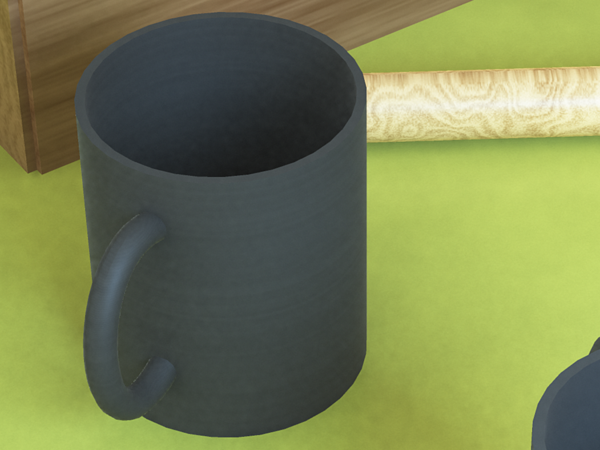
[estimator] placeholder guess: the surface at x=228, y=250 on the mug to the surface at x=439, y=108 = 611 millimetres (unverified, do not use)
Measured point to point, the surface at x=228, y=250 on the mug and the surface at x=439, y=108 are 170 millimetres apart.
